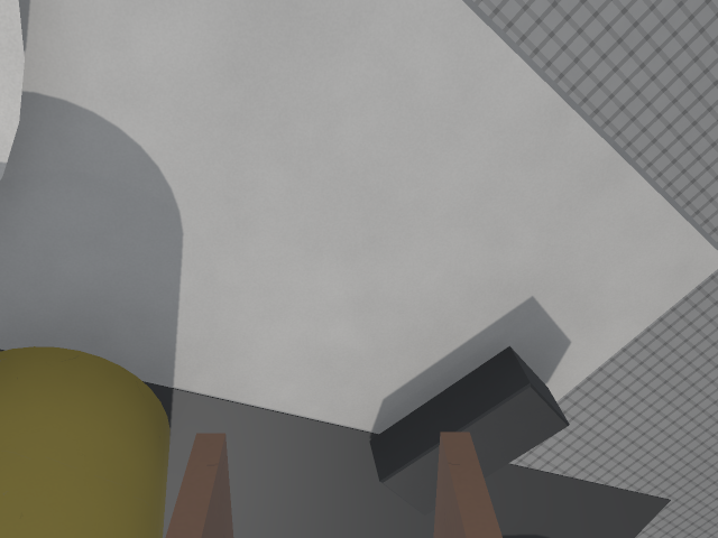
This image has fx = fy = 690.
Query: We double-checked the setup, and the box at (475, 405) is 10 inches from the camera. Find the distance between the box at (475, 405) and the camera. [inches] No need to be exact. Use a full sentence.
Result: The z-distance from the camera to the box at (475, 405) is 10 inches.
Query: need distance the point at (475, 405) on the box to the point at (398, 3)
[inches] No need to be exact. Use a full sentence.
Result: The 3D distance between the point at (475, 405) on the box and the point at (398, 3) comes to 6 inches.
